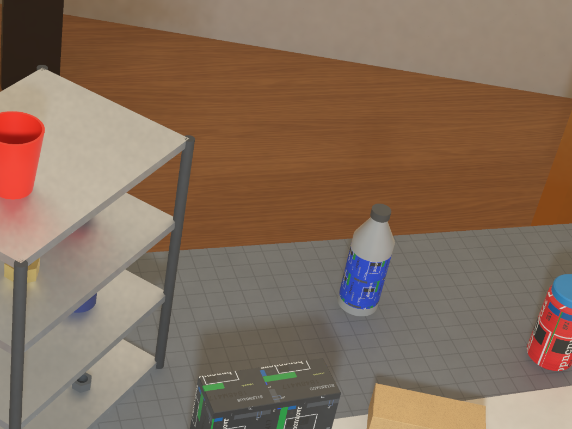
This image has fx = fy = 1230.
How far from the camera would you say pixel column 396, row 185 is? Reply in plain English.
Looks like 3.66 metres.

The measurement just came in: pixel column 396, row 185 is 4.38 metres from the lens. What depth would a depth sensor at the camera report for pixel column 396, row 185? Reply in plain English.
That's given as 4.38 metres.

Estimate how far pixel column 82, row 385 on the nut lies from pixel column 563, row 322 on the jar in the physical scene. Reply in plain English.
0.86 metres

